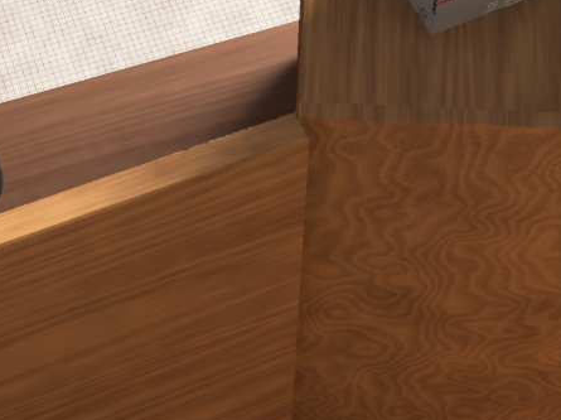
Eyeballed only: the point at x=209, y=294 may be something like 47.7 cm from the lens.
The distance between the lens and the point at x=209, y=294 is 64.6 cm.
